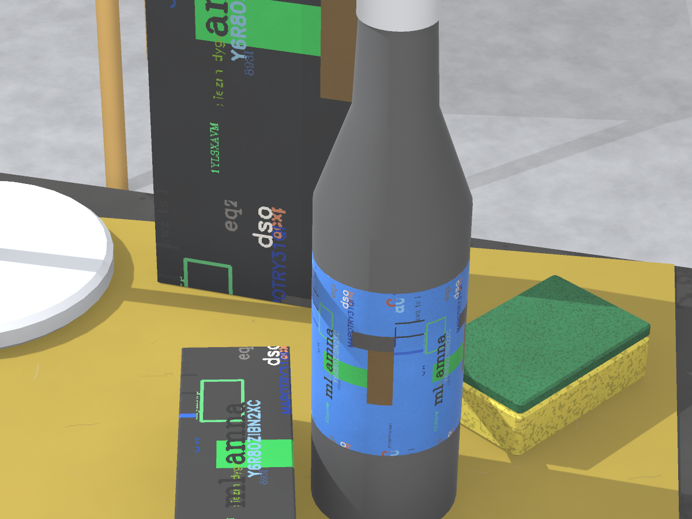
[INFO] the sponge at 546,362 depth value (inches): 32.8
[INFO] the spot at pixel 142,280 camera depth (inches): 36.8
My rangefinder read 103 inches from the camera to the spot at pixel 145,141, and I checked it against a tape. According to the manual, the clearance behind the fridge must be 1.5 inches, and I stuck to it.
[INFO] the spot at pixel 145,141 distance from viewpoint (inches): 103
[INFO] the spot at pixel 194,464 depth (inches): 29.7
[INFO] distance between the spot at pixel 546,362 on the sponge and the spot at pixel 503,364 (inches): 0.7
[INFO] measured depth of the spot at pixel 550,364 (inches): 32.7
